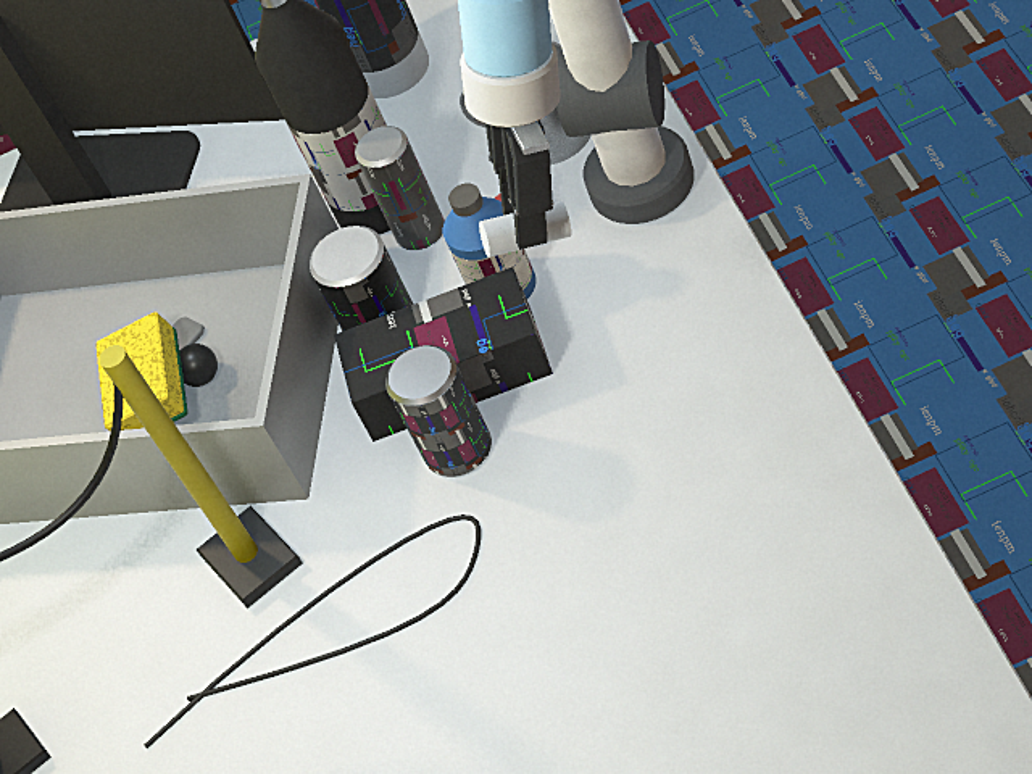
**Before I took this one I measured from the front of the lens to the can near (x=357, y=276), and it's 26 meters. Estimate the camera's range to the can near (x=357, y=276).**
26 meters can't be right. It looks like about 2.04 meters.

